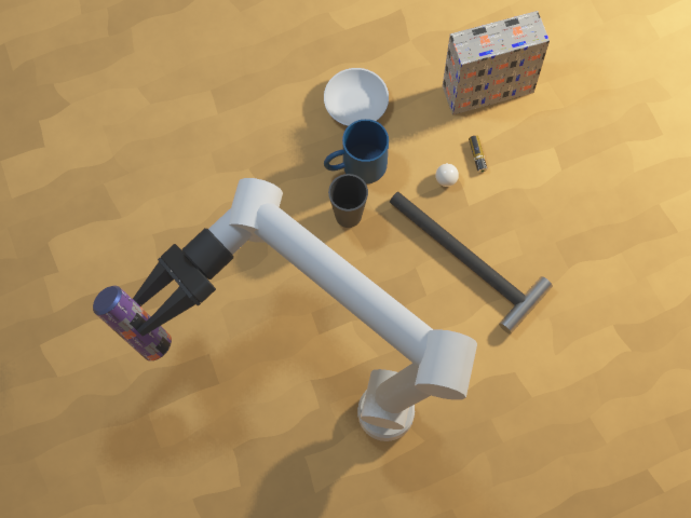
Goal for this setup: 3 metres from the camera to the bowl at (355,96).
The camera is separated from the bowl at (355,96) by 2.3 metres.
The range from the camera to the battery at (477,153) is 2.3 metres.
